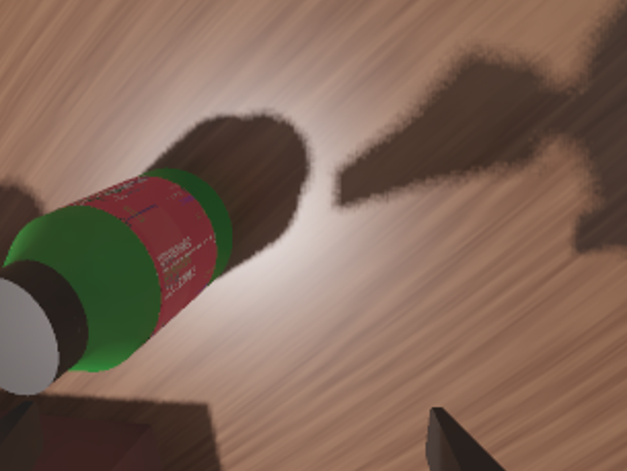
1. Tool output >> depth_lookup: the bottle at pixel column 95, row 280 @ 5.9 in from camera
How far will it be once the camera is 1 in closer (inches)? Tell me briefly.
It works out to 4.9 in.
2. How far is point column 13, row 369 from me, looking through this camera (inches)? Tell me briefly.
The camera is 5.5 in from point column 13, row 369.
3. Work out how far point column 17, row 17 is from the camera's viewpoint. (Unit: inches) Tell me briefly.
Depth: 8.5 in.
